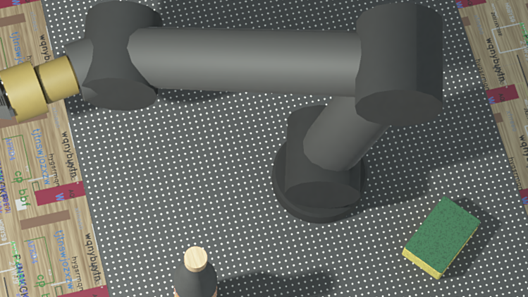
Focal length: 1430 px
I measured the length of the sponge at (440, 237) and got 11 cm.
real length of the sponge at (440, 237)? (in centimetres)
11 cm
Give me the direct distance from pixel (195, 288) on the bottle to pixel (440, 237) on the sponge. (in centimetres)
About 40 cm
